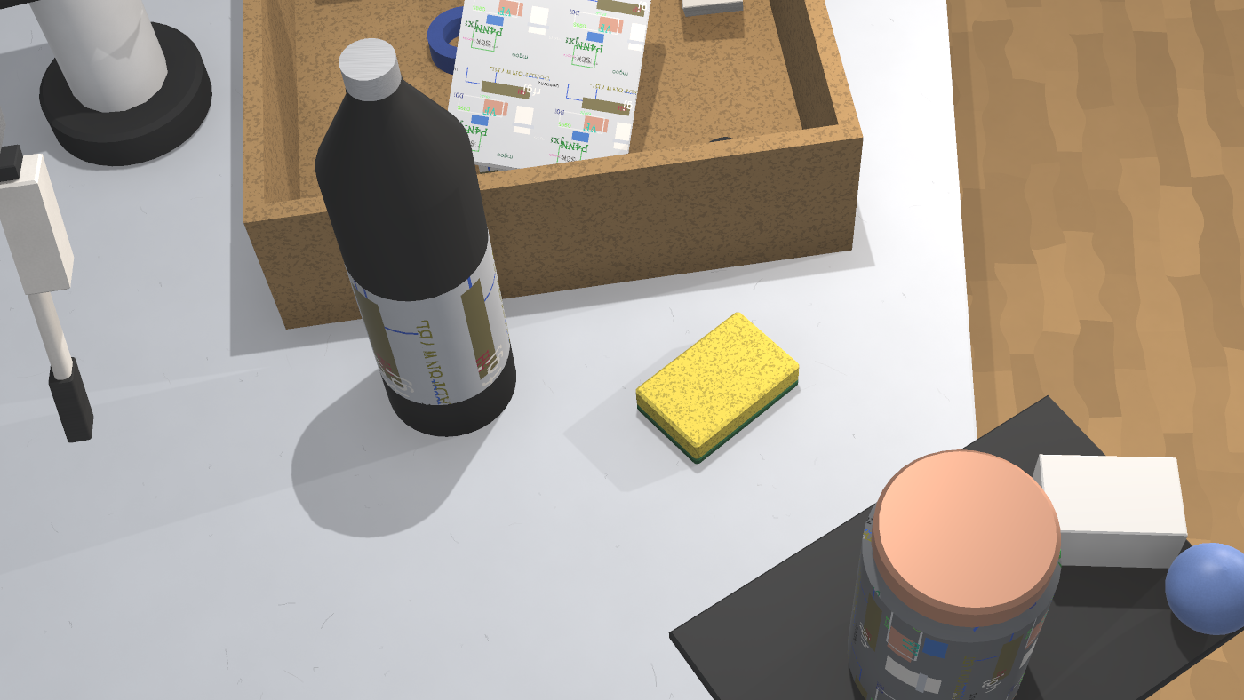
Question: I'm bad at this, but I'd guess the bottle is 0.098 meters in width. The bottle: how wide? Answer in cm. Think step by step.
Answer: Distance from the camera ~ 95.0 cm
Edge pixels: (343, 259), (484, 214)
Apparent size = sqrt((484 - 343)**2 + (259 - 214)**2) = 148 px
Focal length ~ 1650 px
Physical size = distance from the camera * apparent size / focal length = 95.0 * 148 / 1650 = 8.5 cm
